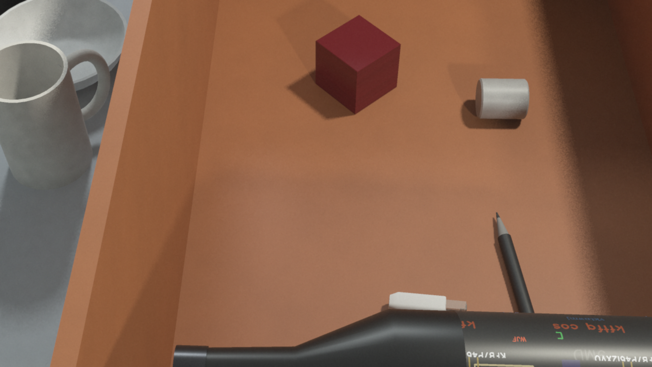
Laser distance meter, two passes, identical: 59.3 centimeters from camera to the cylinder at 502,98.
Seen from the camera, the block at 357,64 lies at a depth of 58.8 centimeters.
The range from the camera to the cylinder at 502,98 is 59.3 centimeters.
